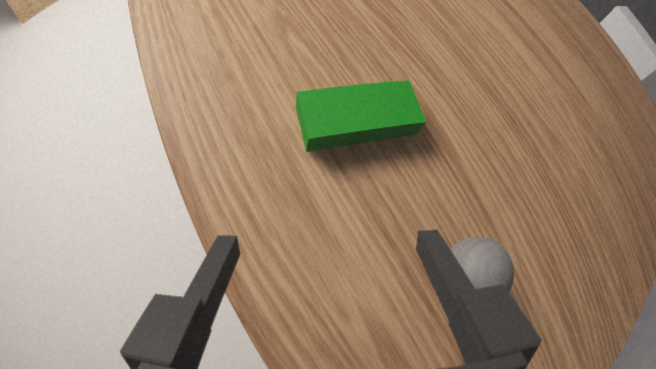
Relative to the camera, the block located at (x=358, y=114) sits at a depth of 27 centimeters.
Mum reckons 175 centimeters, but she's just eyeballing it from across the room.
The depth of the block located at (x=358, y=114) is 27 centimeters.
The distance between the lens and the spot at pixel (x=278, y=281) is 24 centimeters.
